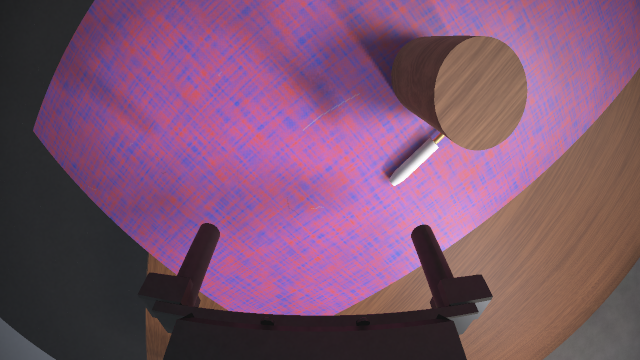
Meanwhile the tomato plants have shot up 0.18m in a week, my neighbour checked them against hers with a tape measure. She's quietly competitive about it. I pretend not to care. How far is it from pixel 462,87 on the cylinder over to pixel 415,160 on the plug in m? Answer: 0.079m
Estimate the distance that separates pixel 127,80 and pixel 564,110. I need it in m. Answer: 0.338m
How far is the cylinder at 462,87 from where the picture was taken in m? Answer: 0.102m
